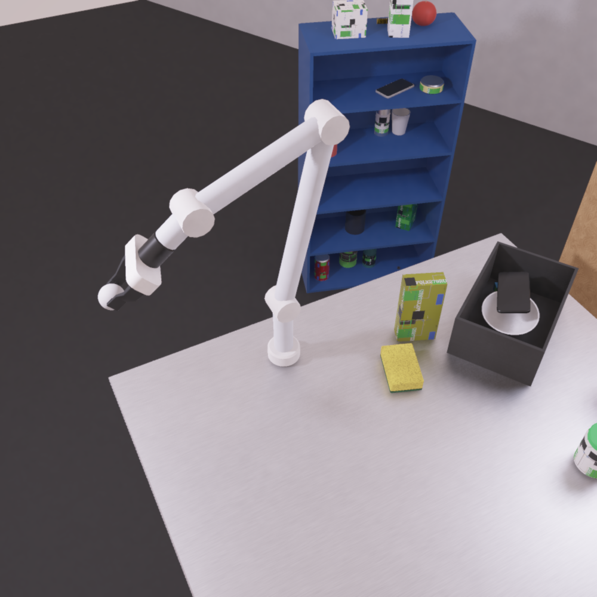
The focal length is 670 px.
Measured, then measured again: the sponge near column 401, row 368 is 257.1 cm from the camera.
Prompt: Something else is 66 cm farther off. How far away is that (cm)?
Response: 323.1 cm

